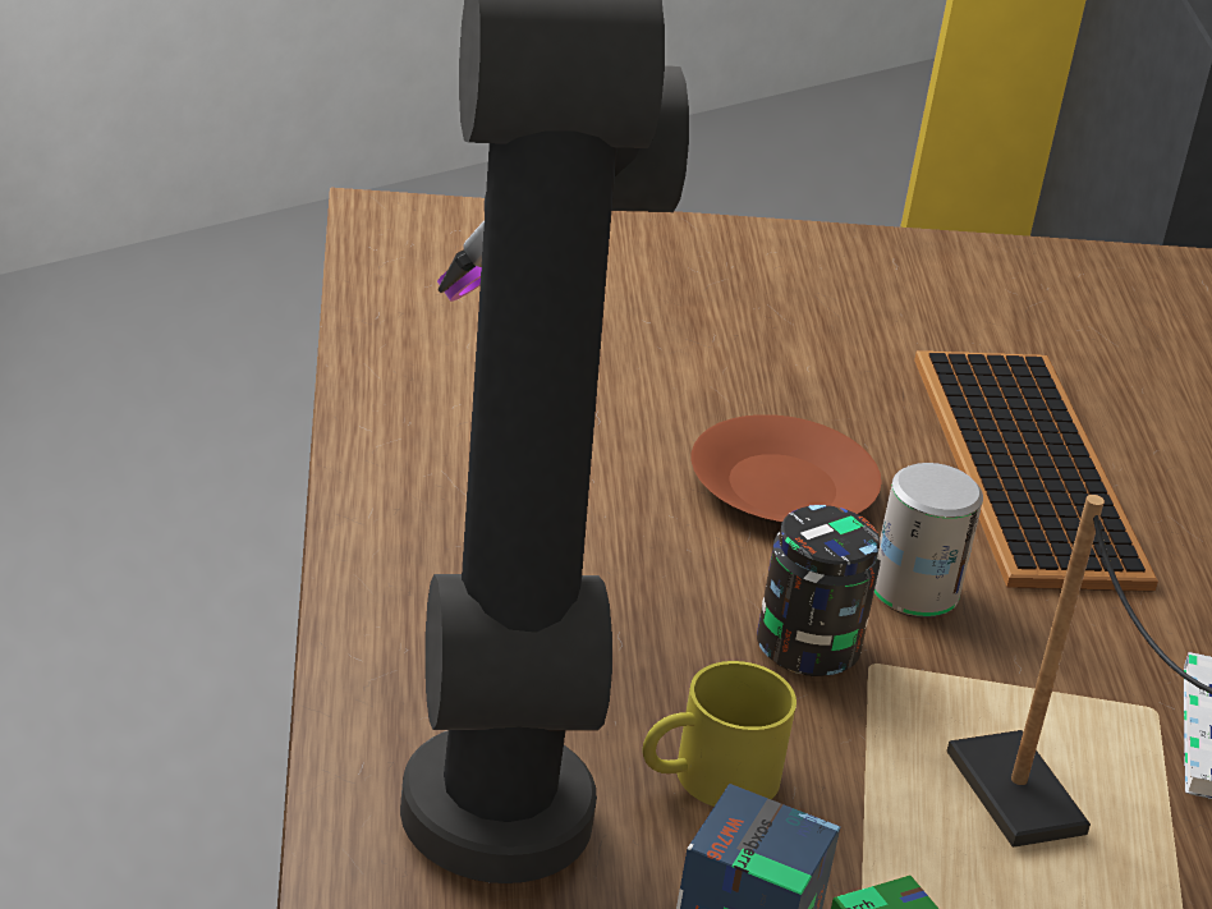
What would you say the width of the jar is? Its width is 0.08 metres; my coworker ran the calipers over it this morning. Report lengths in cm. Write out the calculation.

True size ~ 8.0 cm (from the question)
So the width is 8.0 cm.
